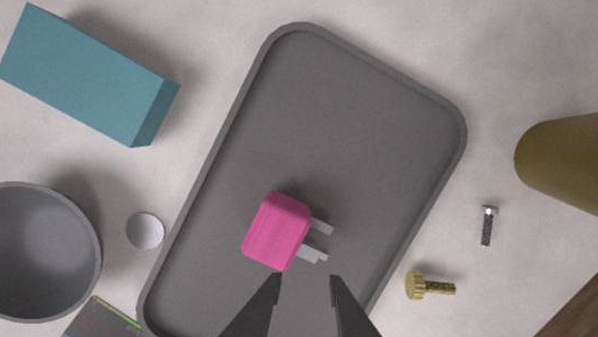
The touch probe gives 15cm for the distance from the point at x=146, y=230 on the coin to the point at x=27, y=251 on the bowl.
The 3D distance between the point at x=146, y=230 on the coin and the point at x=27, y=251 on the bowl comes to 15cm.
